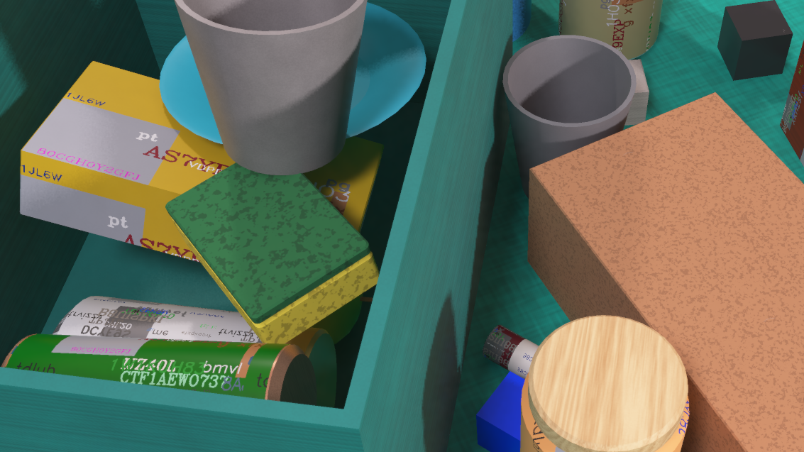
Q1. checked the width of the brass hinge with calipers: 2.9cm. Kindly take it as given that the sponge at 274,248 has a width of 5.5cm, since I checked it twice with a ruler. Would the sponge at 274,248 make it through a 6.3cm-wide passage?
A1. Yes.

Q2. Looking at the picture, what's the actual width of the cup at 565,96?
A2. 7.1cm.

